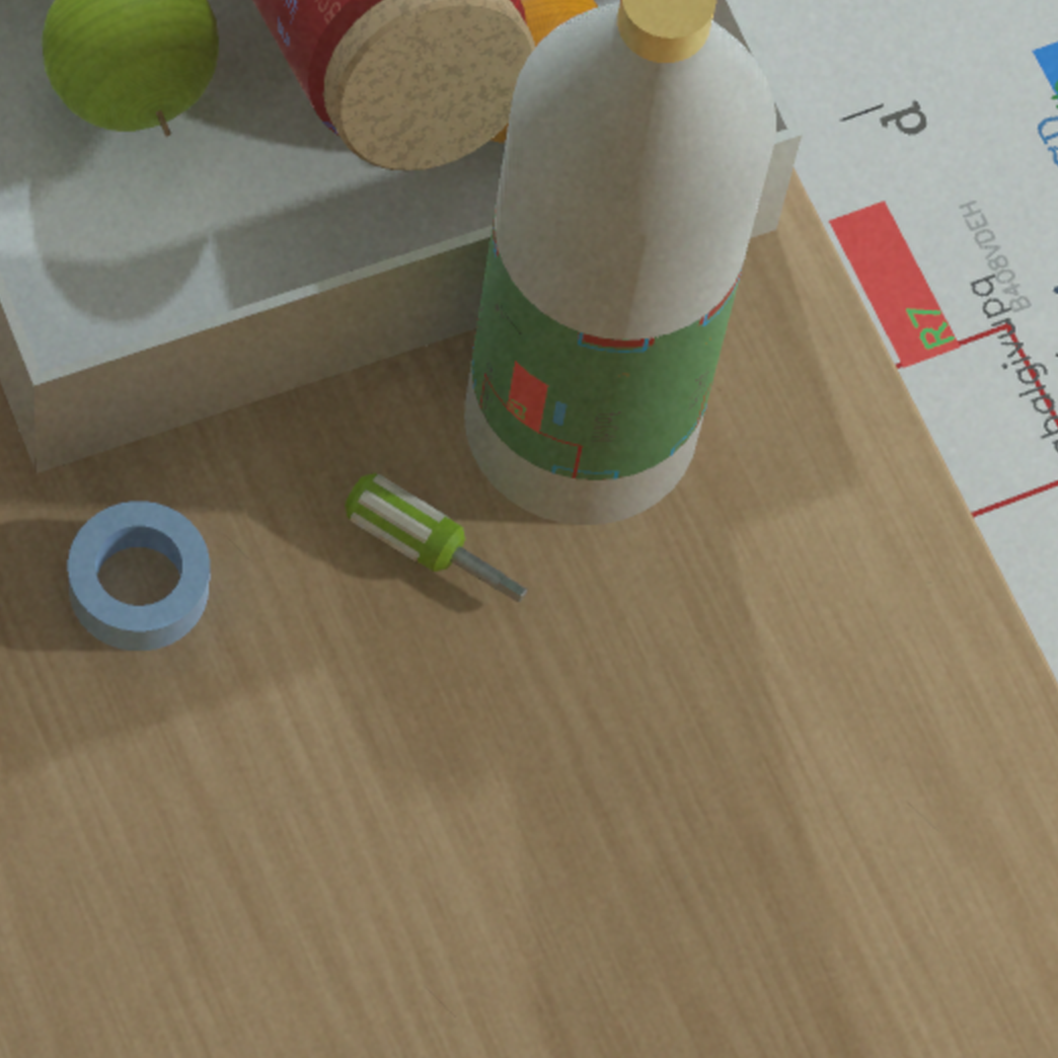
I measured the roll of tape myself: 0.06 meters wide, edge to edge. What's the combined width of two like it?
0.12 meters.
